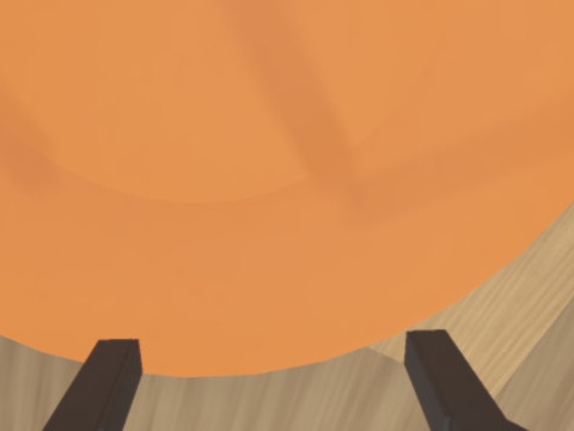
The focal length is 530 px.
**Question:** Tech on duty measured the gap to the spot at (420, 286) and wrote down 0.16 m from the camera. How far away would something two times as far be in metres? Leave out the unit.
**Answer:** 0.32

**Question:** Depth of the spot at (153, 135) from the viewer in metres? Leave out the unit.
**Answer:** 0.154

